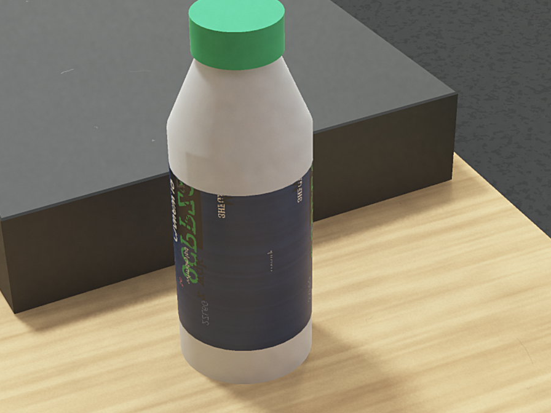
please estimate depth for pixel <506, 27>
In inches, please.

28 inches

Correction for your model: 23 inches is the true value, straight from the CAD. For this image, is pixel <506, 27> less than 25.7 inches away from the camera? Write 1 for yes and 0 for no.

1

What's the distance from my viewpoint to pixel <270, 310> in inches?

14.8 inches

